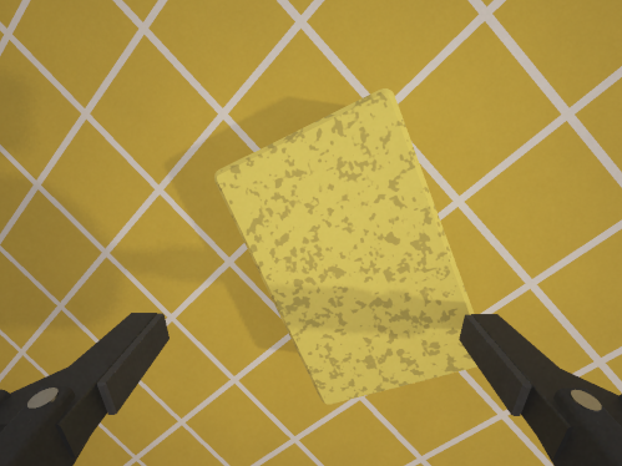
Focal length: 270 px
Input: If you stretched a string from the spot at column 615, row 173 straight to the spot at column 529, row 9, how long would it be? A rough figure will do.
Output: About 0.07 m.
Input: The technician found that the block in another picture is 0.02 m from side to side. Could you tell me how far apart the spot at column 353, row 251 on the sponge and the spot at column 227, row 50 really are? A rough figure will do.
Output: About 0.1 m.
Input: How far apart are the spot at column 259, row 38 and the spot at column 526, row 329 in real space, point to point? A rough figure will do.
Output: About 0.17 m.
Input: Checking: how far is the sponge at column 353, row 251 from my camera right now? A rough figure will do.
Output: About 0.09 m.
